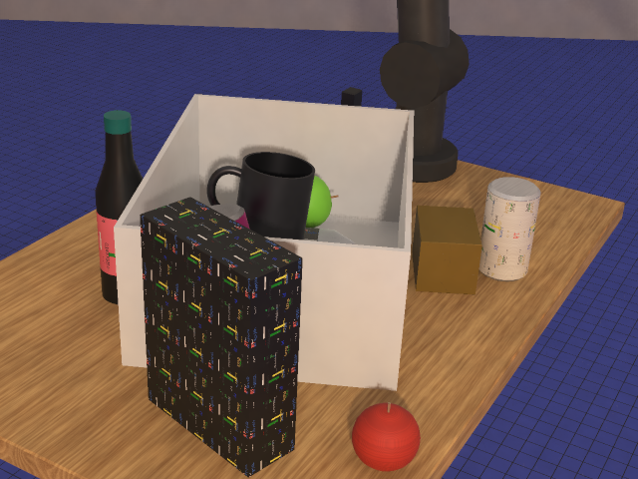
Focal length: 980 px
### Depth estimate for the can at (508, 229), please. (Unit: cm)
About 122.9 centimetres.

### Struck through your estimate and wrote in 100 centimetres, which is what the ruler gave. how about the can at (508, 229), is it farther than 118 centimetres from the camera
No.

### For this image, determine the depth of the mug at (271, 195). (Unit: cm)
About 89.9 centimetres.

